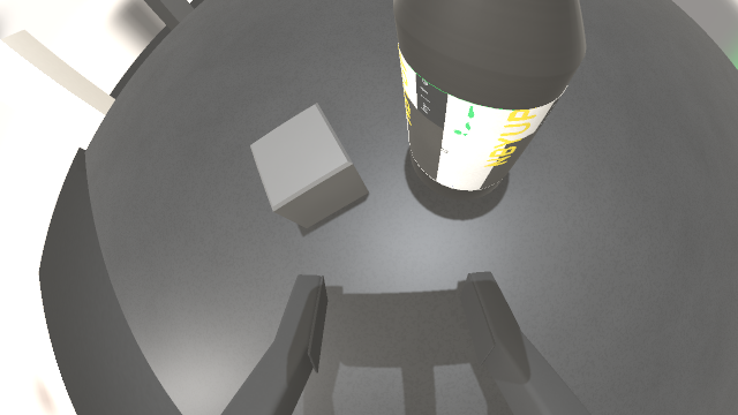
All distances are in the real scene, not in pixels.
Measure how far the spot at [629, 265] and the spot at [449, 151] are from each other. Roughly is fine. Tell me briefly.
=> About 0.13 m, straight-line.
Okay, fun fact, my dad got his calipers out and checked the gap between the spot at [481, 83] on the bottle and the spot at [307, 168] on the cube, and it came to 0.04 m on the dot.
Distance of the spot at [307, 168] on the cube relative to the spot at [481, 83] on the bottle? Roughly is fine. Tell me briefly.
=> 0.04 m, going by the figure you gave.
